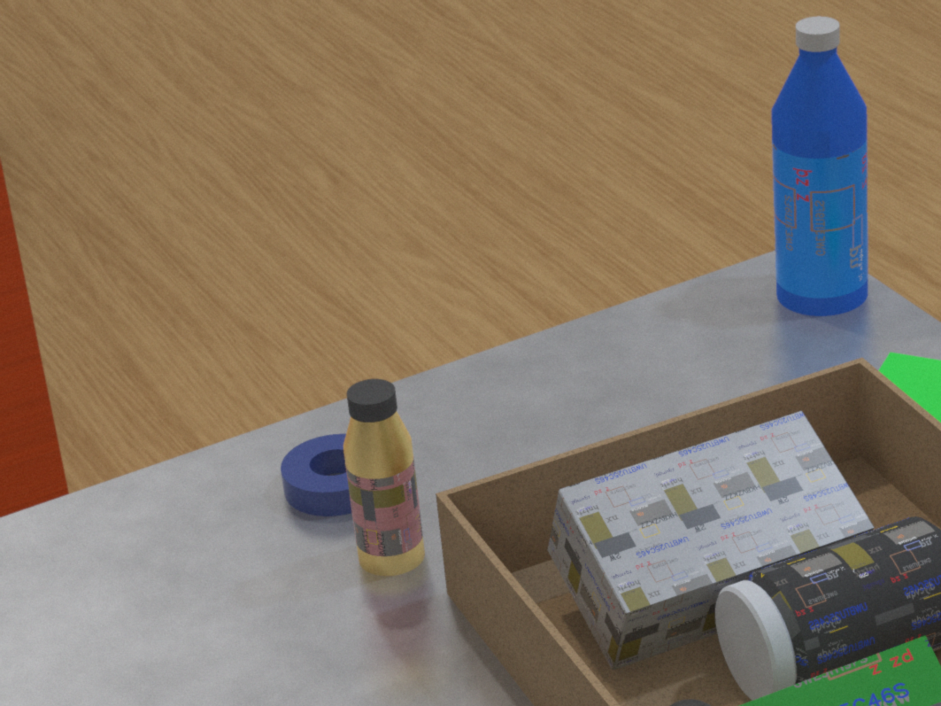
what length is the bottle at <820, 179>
~0.22 meters.
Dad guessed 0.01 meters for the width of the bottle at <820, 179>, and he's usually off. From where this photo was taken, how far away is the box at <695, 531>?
~1.5 meters.
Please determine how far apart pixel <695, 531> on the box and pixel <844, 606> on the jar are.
~0.11 meters.
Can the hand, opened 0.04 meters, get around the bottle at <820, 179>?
No.
